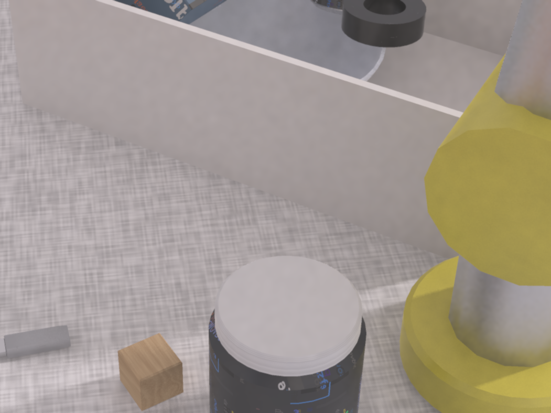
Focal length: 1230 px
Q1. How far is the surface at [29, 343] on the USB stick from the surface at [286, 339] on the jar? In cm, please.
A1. 20.9 cm

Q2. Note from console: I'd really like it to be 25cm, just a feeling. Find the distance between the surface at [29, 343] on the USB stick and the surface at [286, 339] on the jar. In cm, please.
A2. 20.9 cm

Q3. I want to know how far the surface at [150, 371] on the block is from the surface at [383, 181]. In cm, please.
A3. 21.8 cm

